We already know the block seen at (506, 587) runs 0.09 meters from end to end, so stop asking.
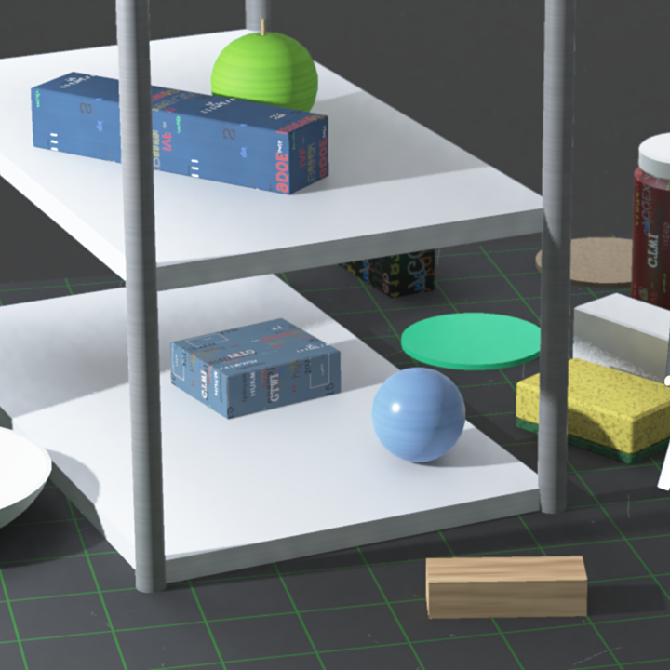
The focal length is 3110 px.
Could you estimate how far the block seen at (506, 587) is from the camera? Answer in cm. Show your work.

Physical span = 9.0 cm, as given
Edges: (426, 588), (586, 586)
Span in pixels = √((586 − 426)² + (588 − 586)²) = 160 px
Distance from the camera = focal length × physical span ÷ span in pixels = 3110 × 9.0 ÷ 160 = 174.9 cm
